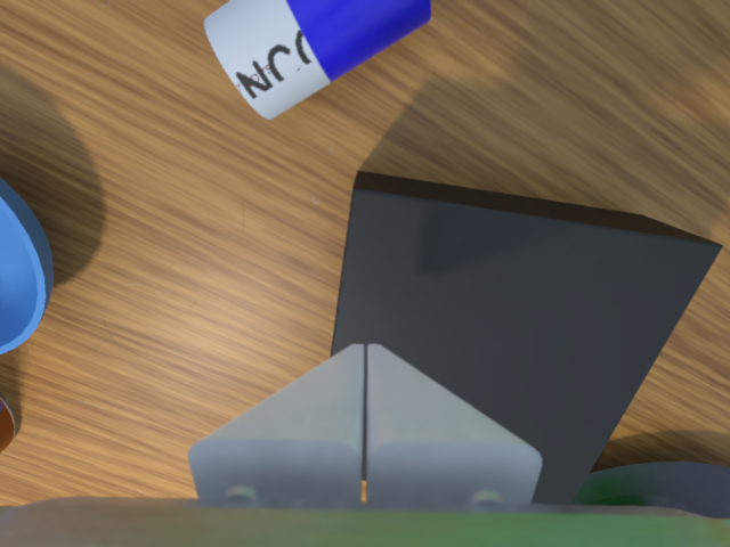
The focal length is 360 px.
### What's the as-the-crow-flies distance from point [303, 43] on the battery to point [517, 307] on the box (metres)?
0.11 metres.

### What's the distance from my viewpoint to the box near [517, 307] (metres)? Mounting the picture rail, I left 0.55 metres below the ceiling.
0.13 metres.

